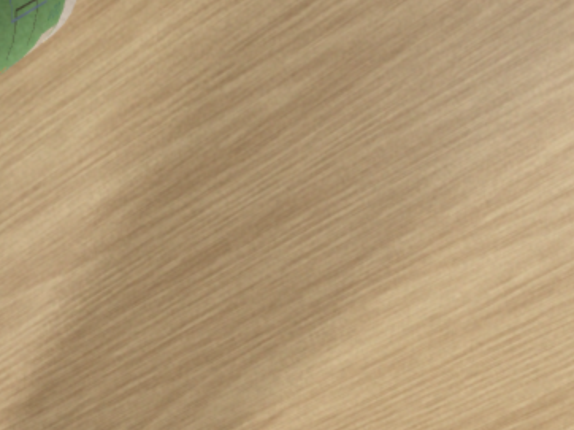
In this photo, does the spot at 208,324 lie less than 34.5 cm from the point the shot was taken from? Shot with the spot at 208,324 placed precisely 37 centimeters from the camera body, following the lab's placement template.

No

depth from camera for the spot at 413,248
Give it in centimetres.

34.7 cm

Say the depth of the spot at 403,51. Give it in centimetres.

30.3 cm

